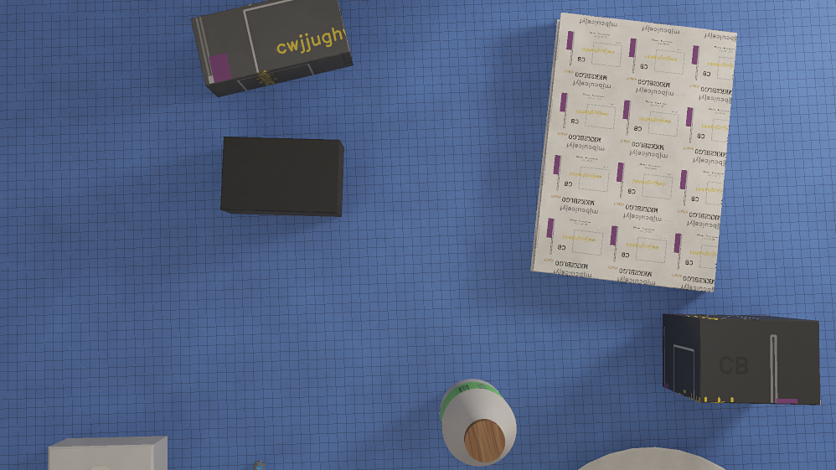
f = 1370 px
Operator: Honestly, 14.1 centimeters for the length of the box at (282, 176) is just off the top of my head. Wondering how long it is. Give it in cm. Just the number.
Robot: 10.6
